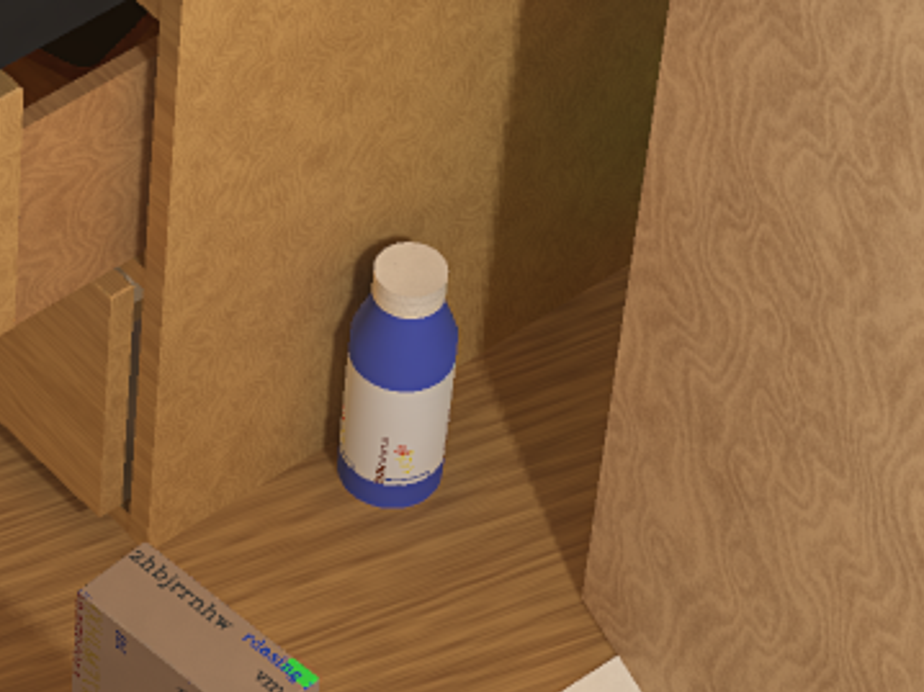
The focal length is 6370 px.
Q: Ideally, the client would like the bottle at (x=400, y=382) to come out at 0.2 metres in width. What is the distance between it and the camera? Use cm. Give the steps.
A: Actual size ≈ 4.2 cm
Edge pixels: (349, 369), (451, 380)
Apparent size = sqrt((451 - 349)^2 + (380 - 369)^2) = 103 px
Distance from the camera = focal length * actual size / apparent size = 6370 * 4.2 / 103 = 259.7 cm
